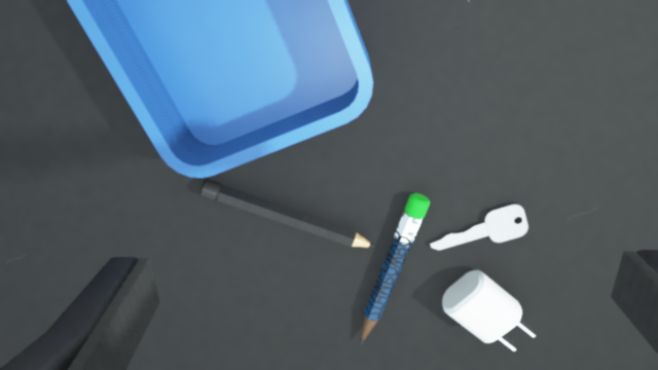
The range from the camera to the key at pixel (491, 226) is 23.3 centimeters.
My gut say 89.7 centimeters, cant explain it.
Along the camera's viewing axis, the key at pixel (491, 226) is 23.3 centimeters out.
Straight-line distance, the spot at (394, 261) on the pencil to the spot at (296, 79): 10 centimeters.
